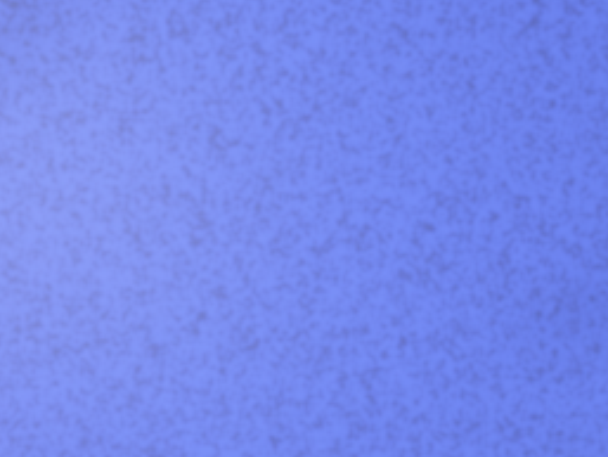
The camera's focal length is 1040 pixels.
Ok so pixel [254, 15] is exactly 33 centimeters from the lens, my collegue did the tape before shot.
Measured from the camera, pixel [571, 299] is 34.1 centimeters away.
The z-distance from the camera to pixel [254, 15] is 33 centimeters.
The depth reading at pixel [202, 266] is 33.1 centimeters.
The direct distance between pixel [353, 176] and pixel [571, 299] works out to 8.2 centimeters.
